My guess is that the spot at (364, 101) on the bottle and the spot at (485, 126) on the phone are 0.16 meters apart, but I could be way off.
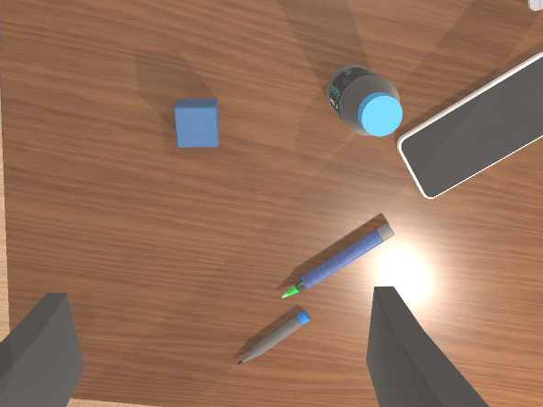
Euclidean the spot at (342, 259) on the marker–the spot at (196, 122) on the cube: 0.212 meters
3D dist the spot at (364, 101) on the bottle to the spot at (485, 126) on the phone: 0.171 meters
